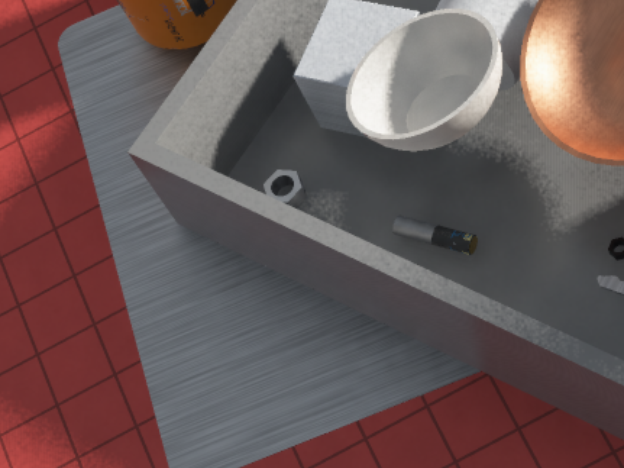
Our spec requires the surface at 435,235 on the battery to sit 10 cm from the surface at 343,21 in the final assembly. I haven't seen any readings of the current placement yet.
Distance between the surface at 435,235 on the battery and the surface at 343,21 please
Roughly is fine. Estimated: 13 cm.
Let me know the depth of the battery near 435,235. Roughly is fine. 107 cm from the camera.
